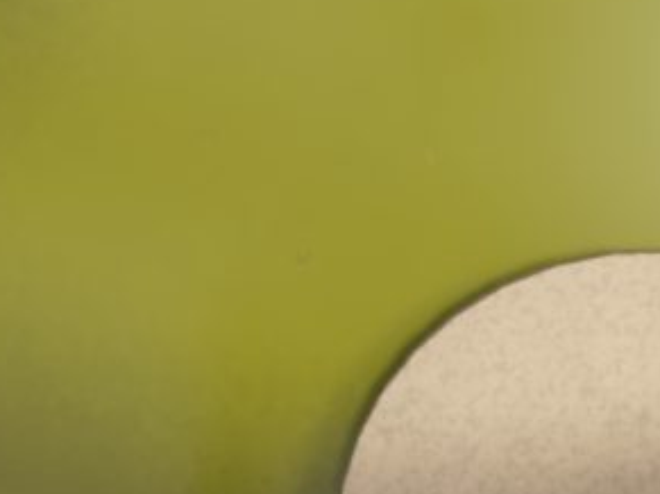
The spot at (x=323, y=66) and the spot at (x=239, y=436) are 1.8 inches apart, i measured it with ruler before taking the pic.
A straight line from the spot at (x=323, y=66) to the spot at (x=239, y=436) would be 1.8 inches long.
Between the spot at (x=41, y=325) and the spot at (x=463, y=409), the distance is 2 inches.
